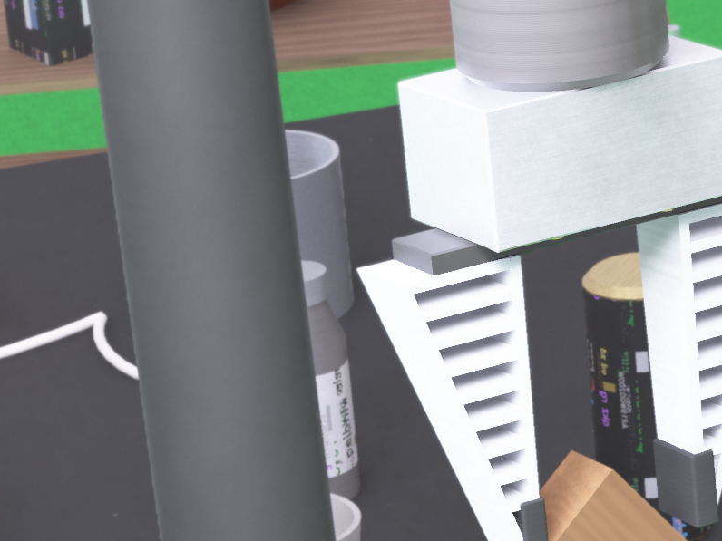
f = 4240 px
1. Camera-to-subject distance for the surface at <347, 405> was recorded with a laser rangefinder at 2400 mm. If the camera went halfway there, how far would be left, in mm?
1200 mm
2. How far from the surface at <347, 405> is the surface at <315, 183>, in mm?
274 mm
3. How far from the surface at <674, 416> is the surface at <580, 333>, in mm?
1280 mm
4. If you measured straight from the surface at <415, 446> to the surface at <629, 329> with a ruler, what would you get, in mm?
254 mm
